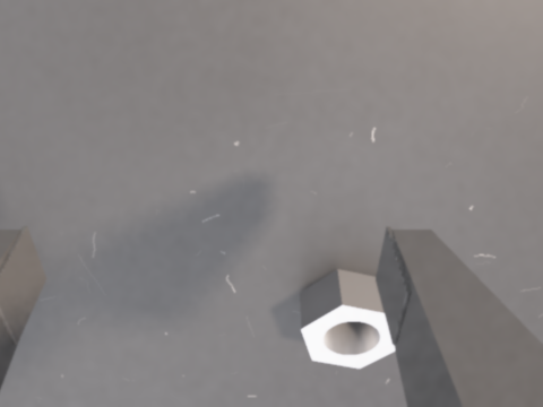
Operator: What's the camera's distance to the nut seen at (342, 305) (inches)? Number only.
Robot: 6.5
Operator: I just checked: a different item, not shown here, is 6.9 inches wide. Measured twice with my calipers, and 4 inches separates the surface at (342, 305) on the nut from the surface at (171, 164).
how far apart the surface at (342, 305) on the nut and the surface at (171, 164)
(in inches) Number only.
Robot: 4
